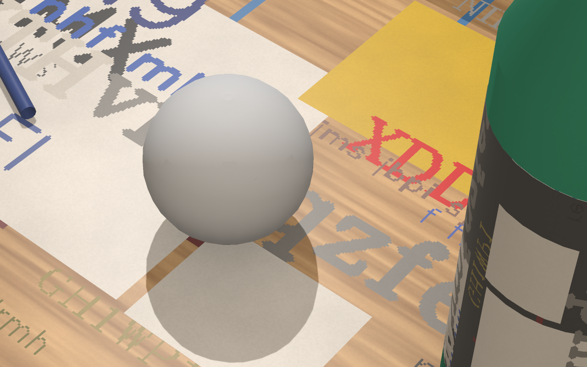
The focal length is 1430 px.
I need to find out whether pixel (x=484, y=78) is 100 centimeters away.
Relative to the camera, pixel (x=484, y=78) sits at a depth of 51 centimeters.
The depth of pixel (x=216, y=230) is 42 centimeters.
